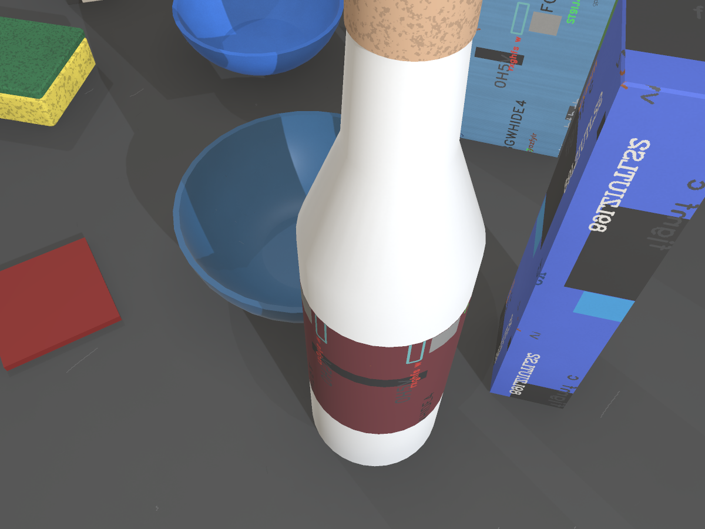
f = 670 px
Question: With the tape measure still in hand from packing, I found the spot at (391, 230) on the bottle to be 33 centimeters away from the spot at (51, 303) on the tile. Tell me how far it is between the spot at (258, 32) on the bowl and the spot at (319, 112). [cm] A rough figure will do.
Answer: 20

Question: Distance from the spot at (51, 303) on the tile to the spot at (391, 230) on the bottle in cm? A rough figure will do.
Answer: 33

